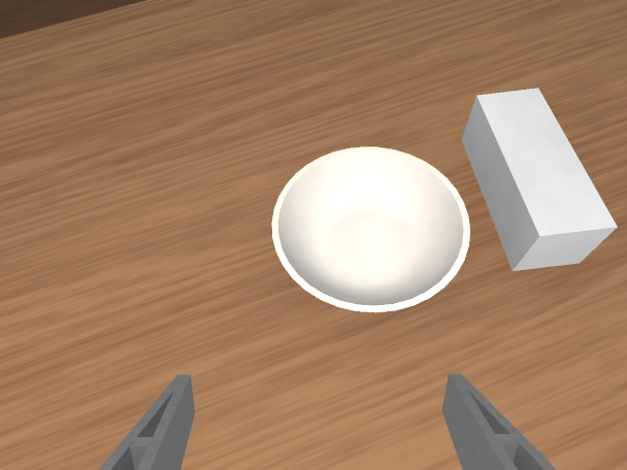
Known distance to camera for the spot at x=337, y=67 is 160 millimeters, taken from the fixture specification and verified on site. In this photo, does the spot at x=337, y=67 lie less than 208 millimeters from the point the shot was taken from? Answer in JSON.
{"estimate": true}
